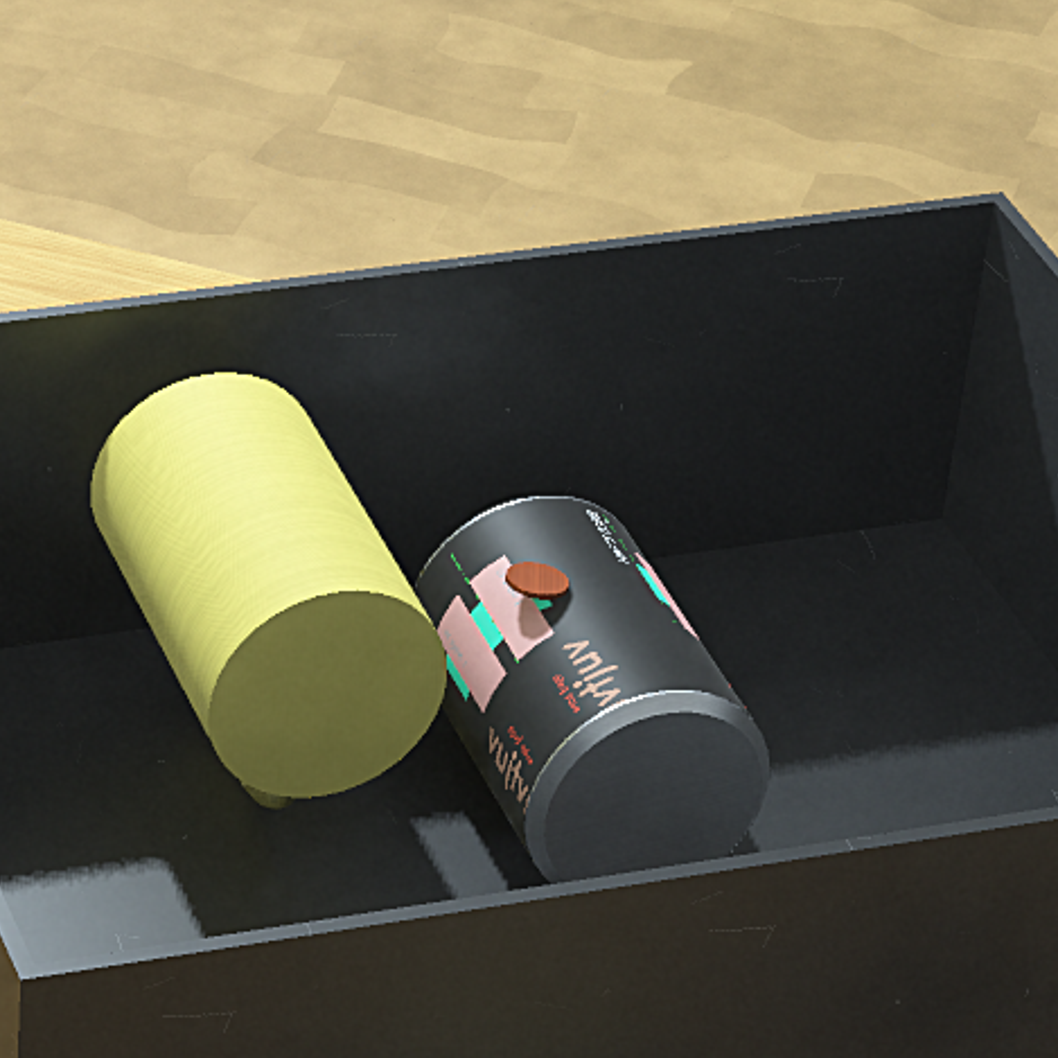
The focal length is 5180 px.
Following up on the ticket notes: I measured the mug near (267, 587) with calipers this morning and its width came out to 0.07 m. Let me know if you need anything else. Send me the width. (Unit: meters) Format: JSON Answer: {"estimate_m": 0.07}
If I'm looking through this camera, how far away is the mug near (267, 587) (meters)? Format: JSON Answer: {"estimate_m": 1.49}
